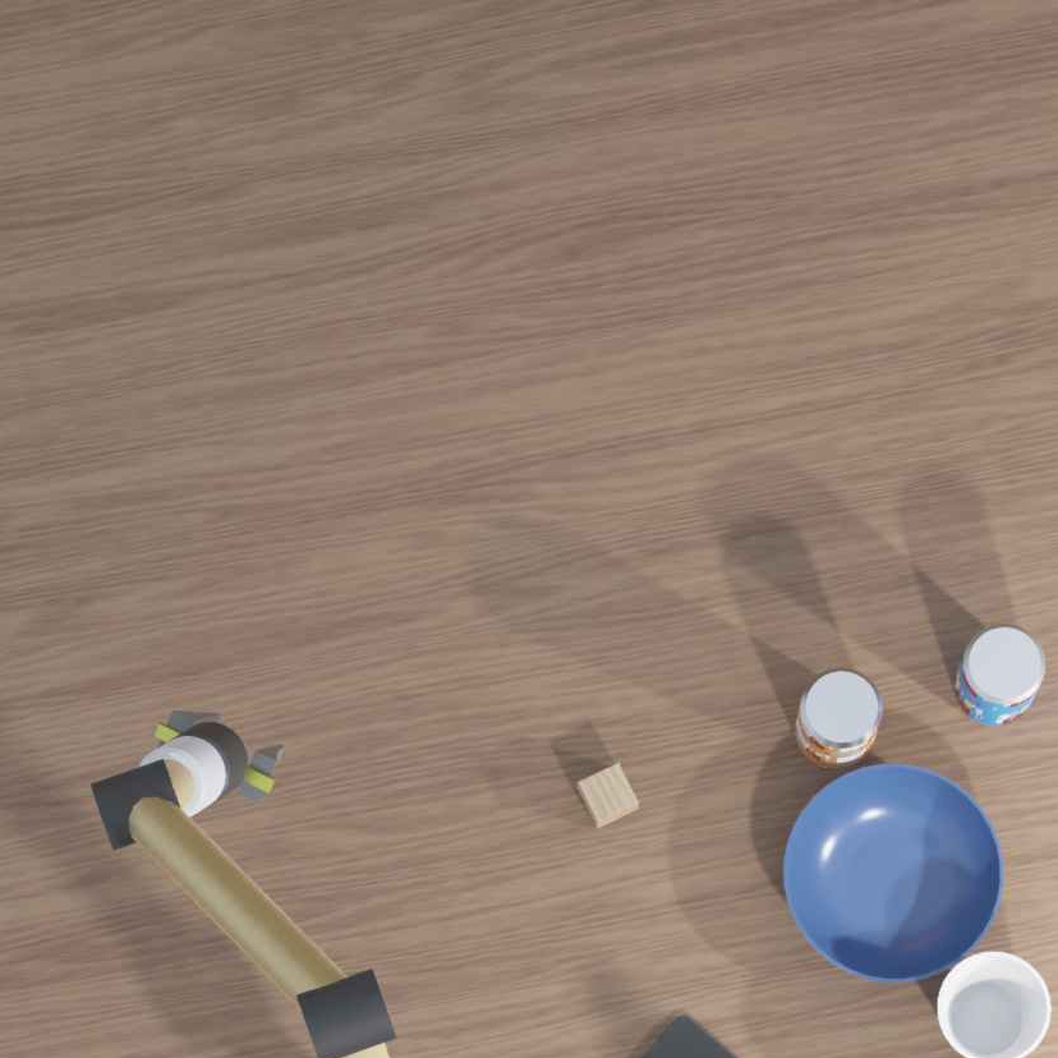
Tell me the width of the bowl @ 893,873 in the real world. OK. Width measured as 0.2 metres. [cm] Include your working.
Actual size = 20.0 cm (given)
Answer: 20.0 cm
